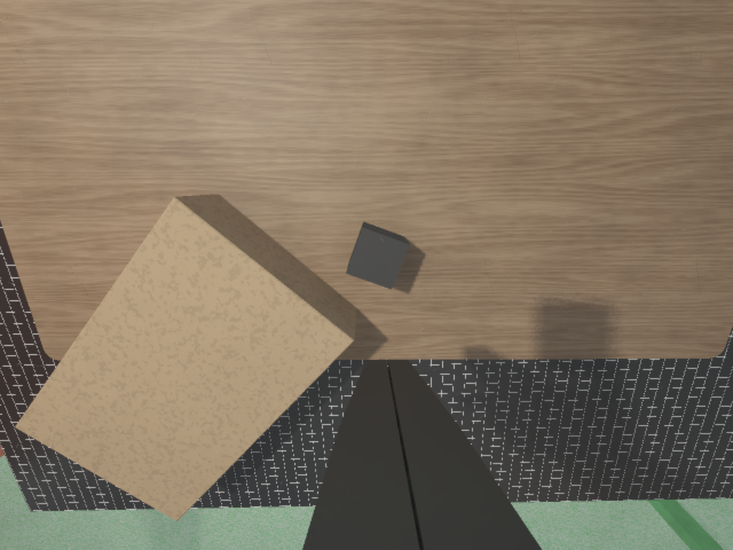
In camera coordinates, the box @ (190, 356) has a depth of 21.2 cm.
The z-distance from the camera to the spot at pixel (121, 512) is 126.2 cm.
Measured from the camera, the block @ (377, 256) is 21.5 cm away.
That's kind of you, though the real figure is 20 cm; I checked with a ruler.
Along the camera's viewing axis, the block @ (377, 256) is 20 cm out.
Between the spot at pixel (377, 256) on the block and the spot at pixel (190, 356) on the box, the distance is 13.5 cm.
